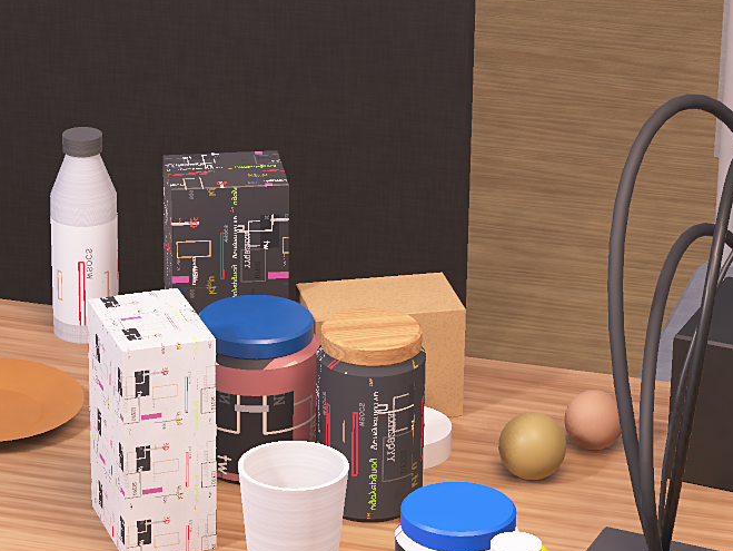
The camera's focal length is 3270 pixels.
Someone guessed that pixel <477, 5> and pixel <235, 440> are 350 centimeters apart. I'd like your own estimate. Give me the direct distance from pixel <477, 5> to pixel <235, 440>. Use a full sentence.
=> From pixel <477, 5> to pixel <235, 440> it is 378 centimeters.
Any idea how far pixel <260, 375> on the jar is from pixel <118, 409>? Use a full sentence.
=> Measured point to point, pixel <260, 375> on the jar and pixel <118, 409> are 14 centimeters apart.
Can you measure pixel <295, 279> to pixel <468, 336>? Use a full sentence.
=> The straight-line distance between pixel <295, 279> and pixel <468, 336> is 33 centimeters.
